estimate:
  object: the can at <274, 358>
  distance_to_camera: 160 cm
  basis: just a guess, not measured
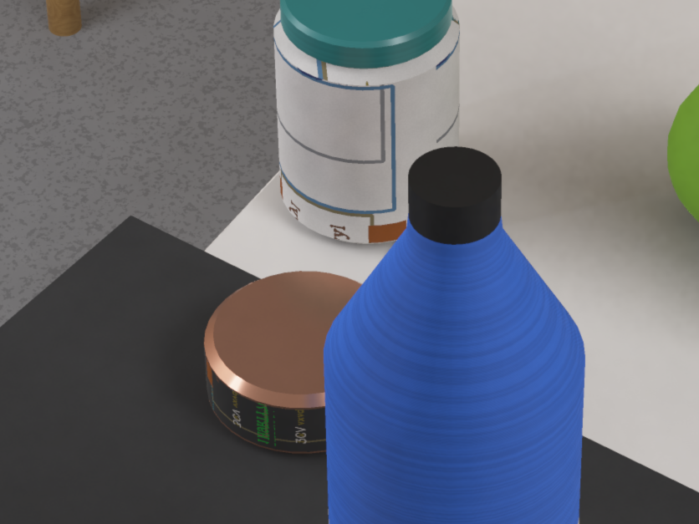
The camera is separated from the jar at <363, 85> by 143 cm.
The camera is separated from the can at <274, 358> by 140 cm.
